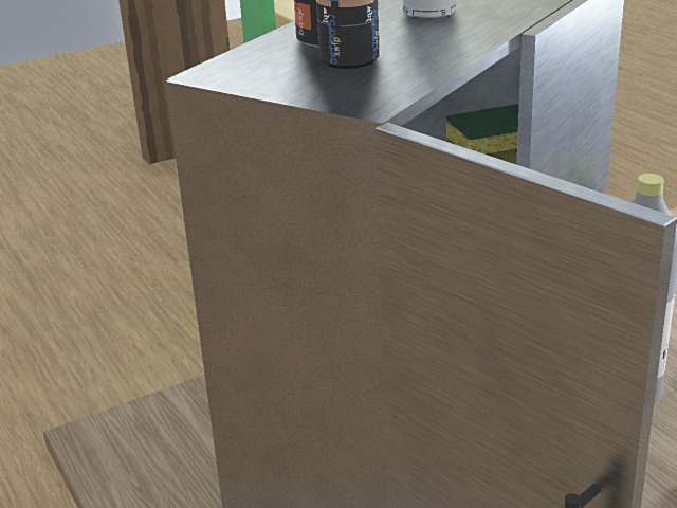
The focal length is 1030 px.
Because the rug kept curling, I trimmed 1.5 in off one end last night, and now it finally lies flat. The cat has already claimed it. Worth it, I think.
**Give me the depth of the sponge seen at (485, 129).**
About 45.7 in.

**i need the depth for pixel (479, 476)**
About 33 in.

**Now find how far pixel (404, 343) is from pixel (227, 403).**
About 10.4 in.

